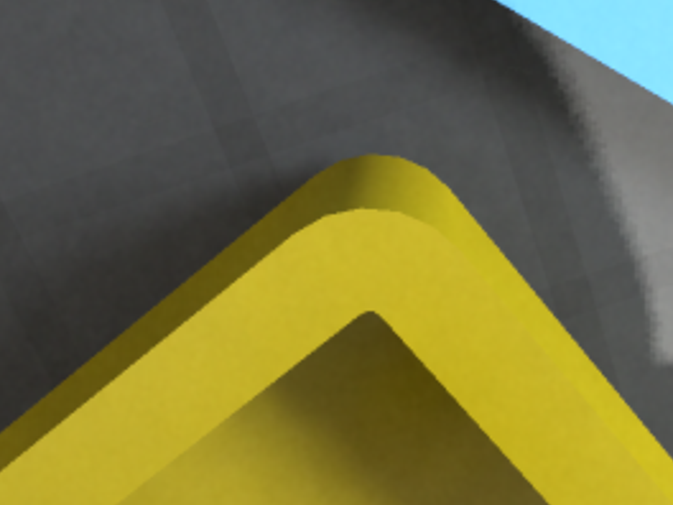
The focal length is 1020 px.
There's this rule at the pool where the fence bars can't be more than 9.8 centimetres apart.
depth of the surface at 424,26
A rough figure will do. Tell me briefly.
About 9 centimetres.

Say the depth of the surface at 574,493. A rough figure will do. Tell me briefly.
About 8 centimetres.

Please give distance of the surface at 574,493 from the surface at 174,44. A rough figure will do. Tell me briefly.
5 centimetres or so.

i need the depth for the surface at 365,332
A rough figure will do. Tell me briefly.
9 centimetres from the camera.

